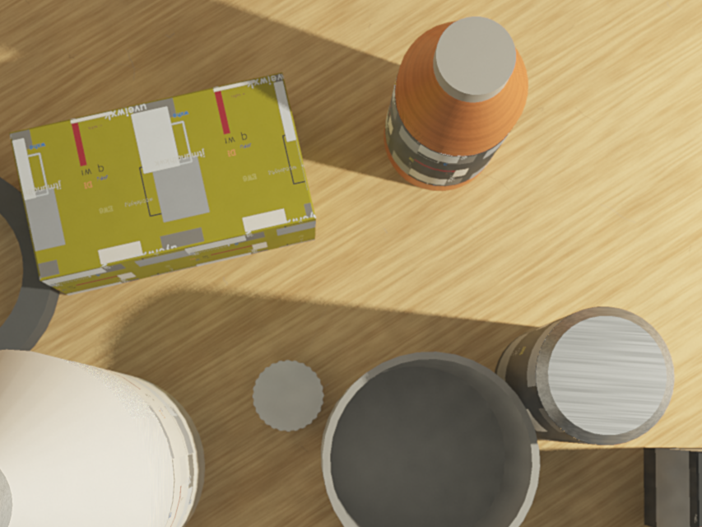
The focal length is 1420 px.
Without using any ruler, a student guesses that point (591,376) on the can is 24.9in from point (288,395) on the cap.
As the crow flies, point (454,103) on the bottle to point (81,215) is 6.6in.
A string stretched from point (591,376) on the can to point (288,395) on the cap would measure 6.5in.
